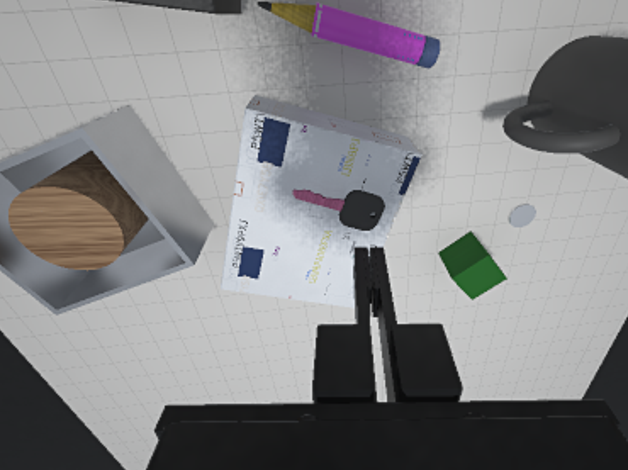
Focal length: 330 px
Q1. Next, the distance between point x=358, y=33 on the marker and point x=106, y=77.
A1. 14.7 cm

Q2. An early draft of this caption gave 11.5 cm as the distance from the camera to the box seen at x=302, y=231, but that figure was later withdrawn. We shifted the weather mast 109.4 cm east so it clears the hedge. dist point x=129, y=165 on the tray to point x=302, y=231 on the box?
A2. 10.4 cm

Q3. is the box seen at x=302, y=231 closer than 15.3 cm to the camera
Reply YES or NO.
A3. NO

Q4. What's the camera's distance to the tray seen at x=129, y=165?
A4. 19.1 cm

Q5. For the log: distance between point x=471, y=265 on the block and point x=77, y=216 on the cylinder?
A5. 24.7 cm

